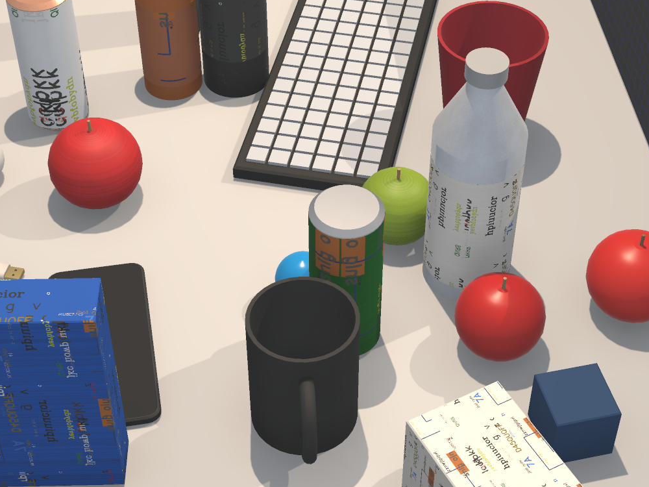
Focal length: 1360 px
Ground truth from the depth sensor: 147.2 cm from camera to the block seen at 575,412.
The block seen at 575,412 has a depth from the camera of 147.2 cm.
